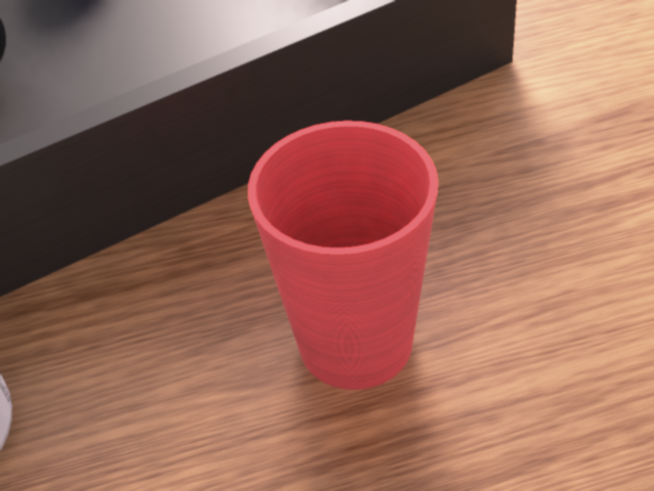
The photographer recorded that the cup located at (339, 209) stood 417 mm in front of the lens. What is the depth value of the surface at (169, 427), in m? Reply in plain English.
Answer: Along the camera's viewing axis, the surface at (169, 427) is 0.417 meters out.
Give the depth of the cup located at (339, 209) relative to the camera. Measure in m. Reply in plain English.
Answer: The distance from the camera to the cup located at (339, 209) is 0.417 meters.
